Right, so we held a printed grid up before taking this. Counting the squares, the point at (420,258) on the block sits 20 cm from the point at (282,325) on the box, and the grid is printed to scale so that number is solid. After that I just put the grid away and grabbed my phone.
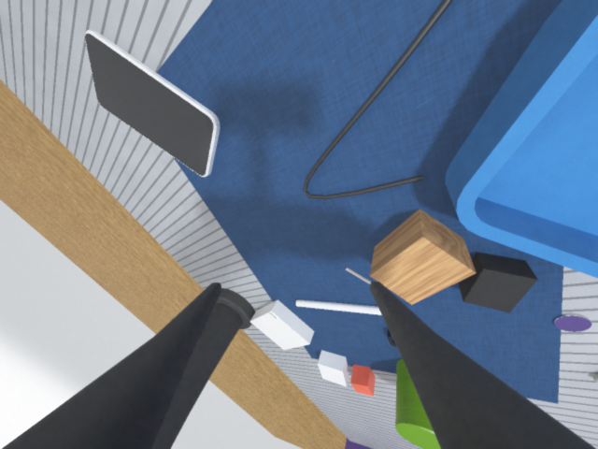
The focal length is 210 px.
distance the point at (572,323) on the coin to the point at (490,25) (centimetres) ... 19
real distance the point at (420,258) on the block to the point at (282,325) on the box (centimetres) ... 20
